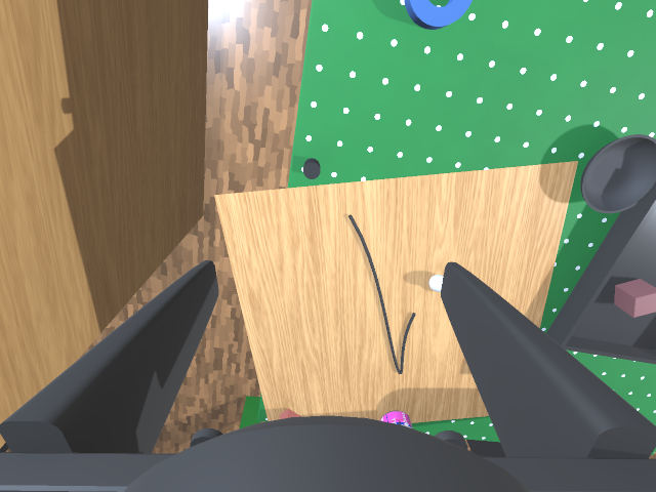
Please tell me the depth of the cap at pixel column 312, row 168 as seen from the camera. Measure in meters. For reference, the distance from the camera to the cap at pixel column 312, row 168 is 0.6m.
The distance between the lens and the cap at pixel column 312, row 168 is 0.6m.
